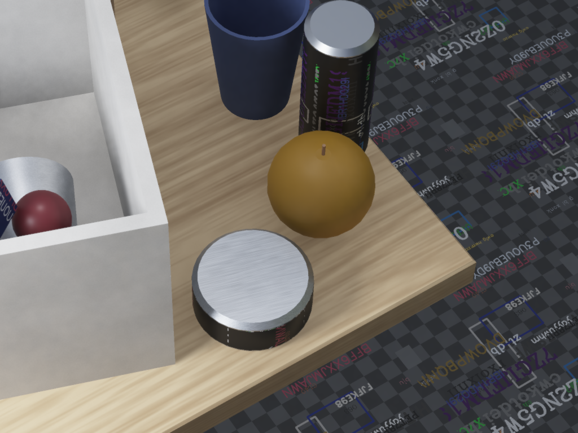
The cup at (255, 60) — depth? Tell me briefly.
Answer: Its depth is about 125.5 centimeters.
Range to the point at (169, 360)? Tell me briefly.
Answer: That's 119.3 centimeters.
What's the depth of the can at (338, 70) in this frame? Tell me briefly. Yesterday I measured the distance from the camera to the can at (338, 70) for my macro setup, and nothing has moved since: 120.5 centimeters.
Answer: Depth: 120.5 centimeters.
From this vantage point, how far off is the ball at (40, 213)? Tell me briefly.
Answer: The camera is 113.4 centimeters from the ball at (40, 213).
